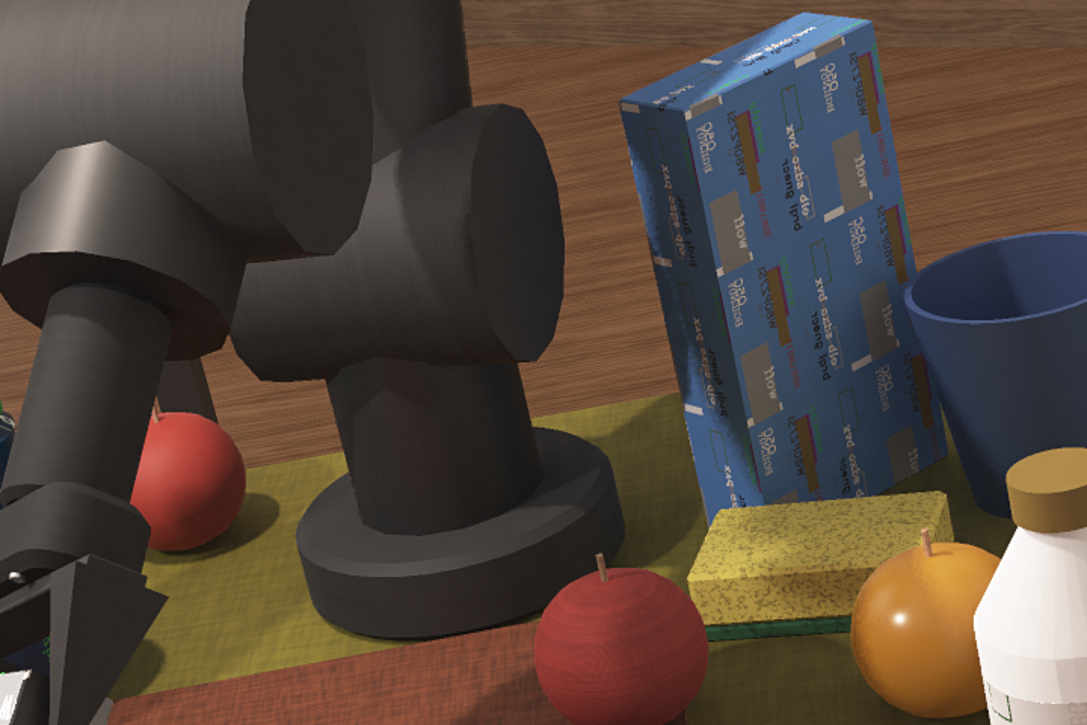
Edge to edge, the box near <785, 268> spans 11 cm.
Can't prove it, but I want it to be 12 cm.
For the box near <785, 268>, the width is 11 cm.
